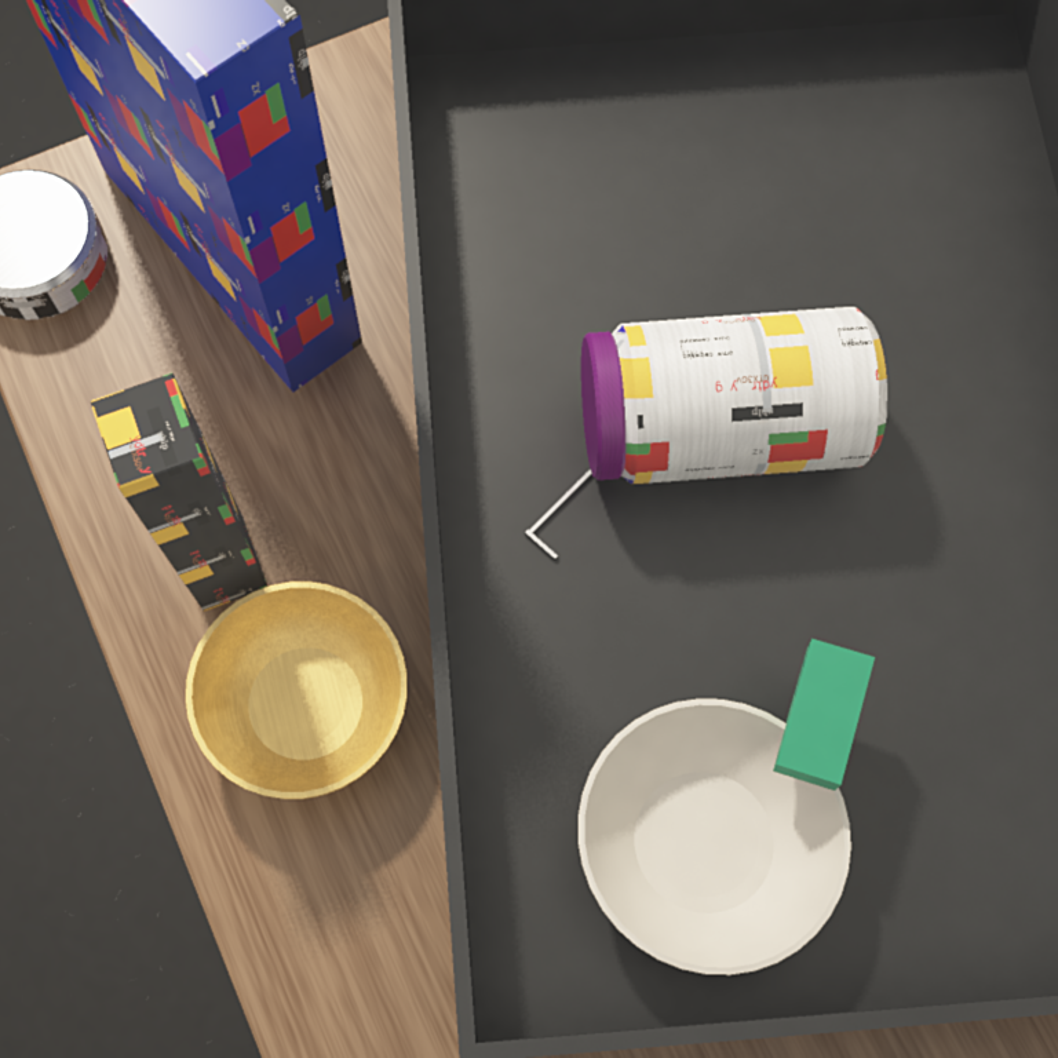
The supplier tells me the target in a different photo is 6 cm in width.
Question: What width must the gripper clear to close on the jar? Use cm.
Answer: I'd estimate 8.3 centimetres.

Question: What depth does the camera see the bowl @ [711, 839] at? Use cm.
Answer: It's roughly 72.2 centimetres from the lens.

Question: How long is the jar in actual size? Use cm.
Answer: Around 15.4 centimetres, longest side.

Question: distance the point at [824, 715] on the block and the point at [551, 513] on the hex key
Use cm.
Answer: About 18.9 centimetres apart.

